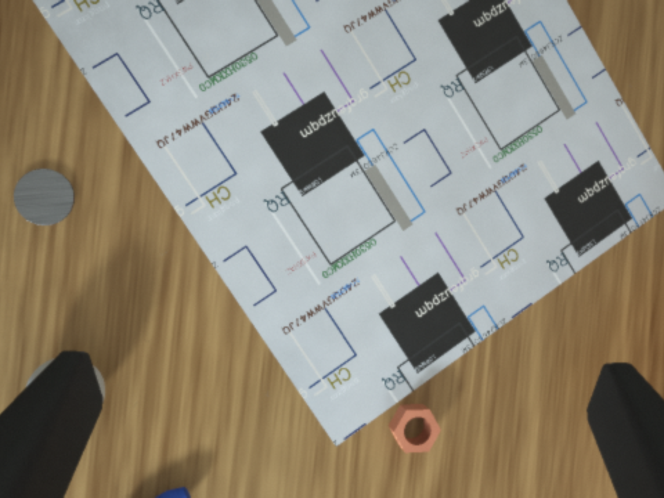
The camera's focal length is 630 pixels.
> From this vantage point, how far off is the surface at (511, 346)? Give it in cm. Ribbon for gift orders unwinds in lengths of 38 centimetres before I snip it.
Close to 30 centimetres.
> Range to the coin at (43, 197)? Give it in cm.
Roughly 26 centimetres.
